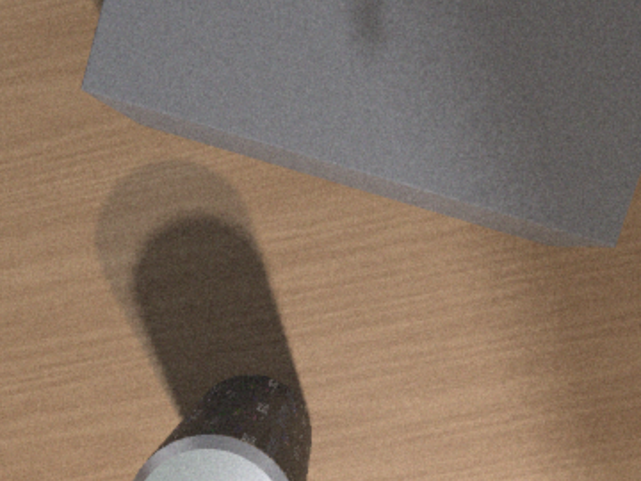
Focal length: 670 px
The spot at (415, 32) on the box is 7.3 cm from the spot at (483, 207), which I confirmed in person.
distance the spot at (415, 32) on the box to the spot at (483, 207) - 7.3 cm
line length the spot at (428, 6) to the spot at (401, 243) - 12.5 cm
